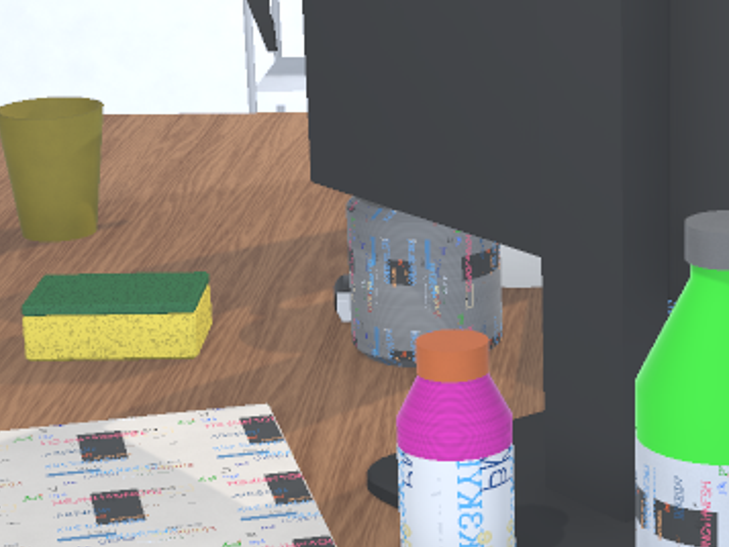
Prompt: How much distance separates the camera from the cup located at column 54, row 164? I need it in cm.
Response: 149.3 centimeters

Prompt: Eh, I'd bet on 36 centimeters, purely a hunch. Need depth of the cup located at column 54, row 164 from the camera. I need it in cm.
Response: 149.3 centimeters

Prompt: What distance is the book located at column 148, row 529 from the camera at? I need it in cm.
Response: 98.8 centimeters

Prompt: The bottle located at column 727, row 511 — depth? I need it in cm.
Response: 77.4 centimeters

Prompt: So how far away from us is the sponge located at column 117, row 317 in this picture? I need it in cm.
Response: 126.1 centimeters

